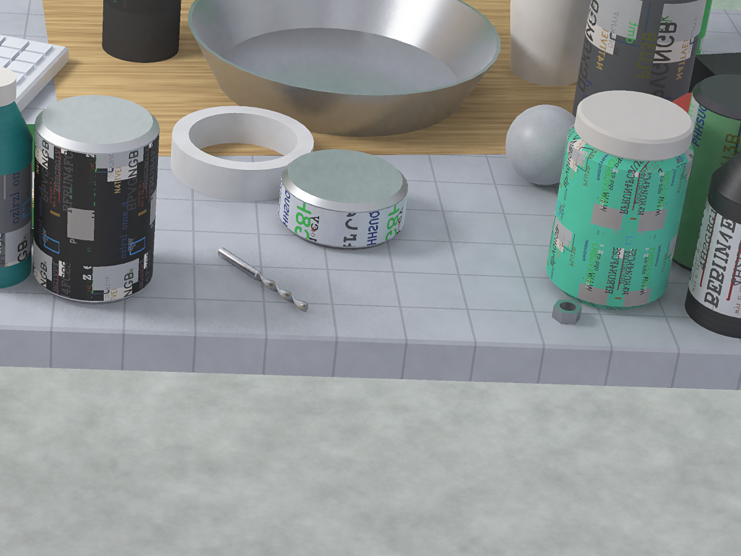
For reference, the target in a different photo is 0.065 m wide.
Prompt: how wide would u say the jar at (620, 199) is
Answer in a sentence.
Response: The width of the jar at (620, 199) is 0.078 m.

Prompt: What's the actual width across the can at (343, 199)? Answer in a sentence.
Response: The span of the can at (343, 199) from edge to edge is 0.084 m.

